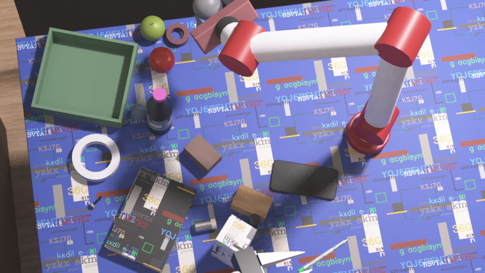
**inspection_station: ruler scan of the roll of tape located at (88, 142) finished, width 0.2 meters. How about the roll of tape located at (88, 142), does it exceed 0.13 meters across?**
Yes

